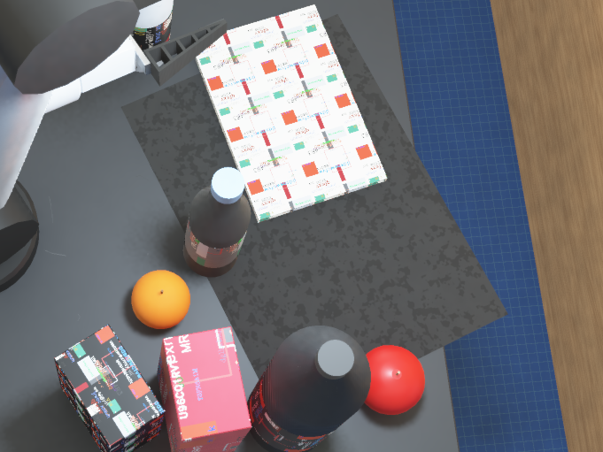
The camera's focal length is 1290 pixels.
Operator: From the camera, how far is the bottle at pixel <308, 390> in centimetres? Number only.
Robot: 109.1
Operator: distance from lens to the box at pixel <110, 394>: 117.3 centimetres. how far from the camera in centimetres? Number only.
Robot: 117.3
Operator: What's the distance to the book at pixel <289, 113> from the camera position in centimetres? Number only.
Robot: 143.9
